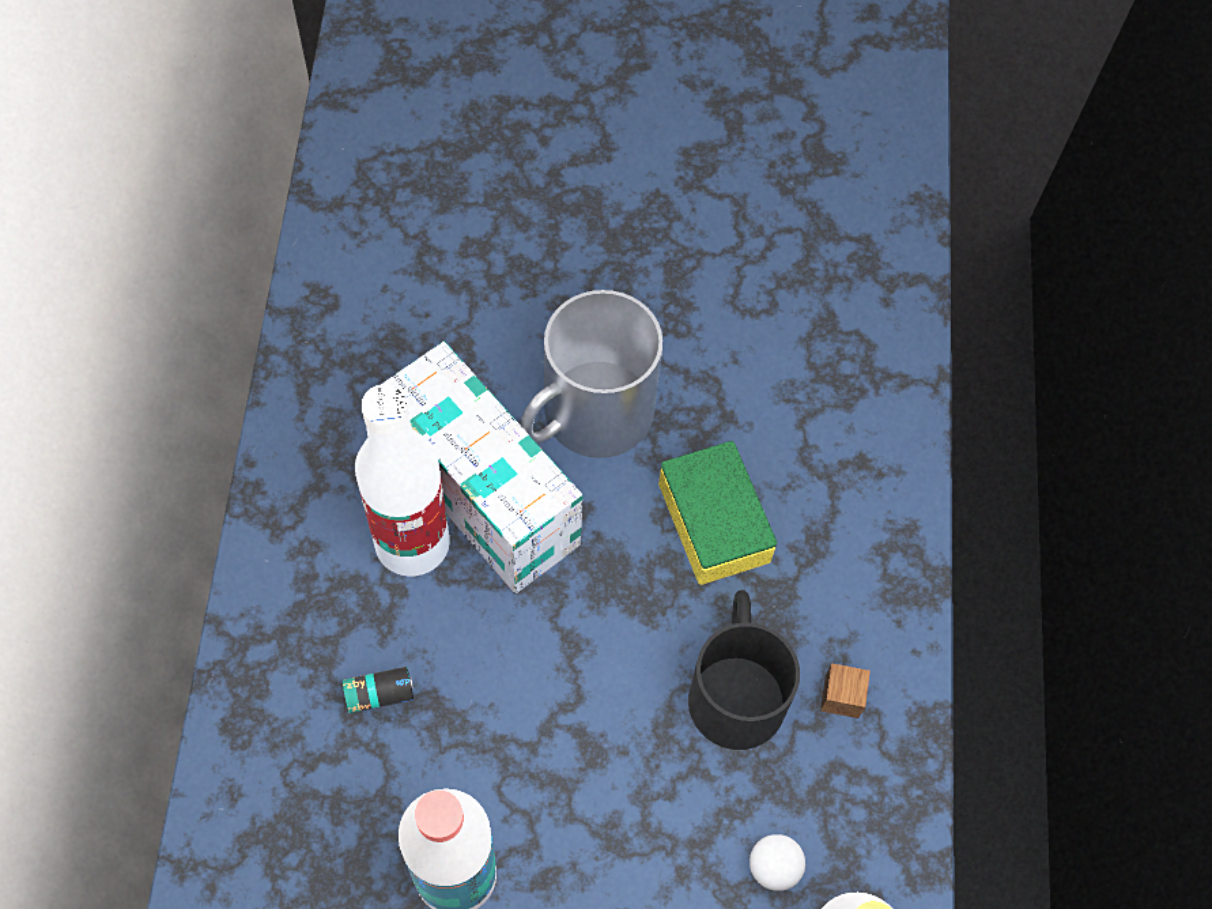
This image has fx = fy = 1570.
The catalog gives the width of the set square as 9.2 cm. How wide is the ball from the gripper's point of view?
3.8 cm.

